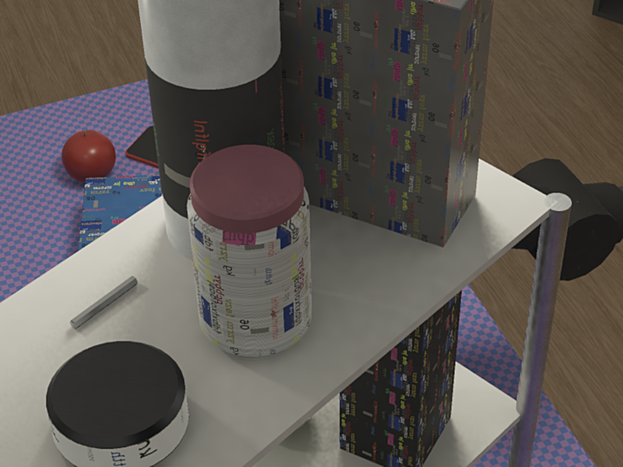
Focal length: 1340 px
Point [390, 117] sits 894 mm from the camera.
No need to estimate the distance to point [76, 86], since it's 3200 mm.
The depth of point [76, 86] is 3200 mm.
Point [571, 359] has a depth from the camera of 2548 mm.
